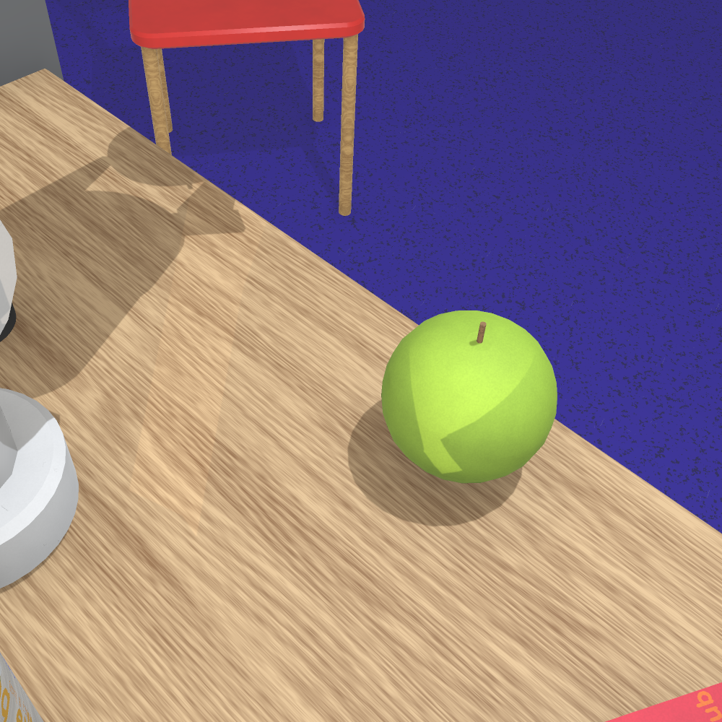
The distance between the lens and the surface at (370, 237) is 76.8 in.
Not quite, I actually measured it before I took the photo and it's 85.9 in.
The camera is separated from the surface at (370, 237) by 85.9 in.
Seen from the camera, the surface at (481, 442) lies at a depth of 15.6 in.
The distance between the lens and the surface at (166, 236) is 22.2 in.
